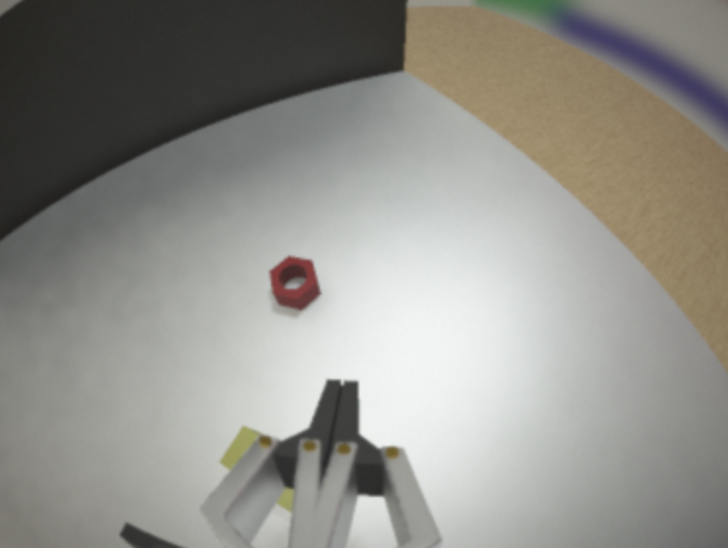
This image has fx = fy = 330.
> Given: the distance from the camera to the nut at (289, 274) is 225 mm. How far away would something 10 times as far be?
Going by the figure you gave, it's 2250 mm.
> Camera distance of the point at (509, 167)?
The camera is 293 mm from the point at (509, 167).
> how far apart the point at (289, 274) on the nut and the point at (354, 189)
It comes to 100 mm.
